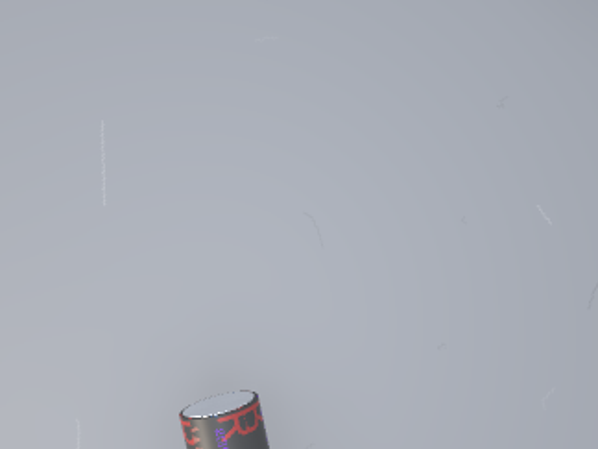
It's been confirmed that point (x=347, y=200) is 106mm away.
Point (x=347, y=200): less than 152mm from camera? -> yep
